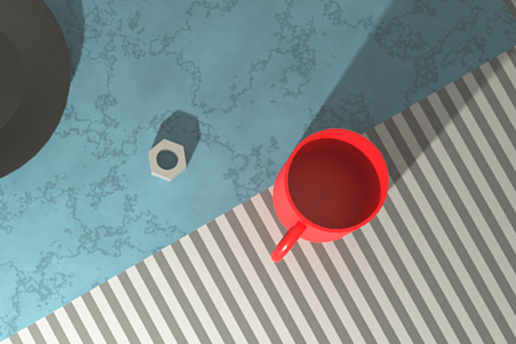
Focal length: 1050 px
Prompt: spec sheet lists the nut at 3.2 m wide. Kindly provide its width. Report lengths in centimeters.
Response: I think there's been a mix-up: it looks like 3.2 centimeters, not 3.2 m.

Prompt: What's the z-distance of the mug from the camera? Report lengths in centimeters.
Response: 96.7 centimeters

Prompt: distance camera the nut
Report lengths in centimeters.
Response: 95.6 centimeters

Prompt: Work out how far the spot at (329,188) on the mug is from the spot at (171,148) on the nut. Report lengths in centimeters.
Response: 15 centimeters

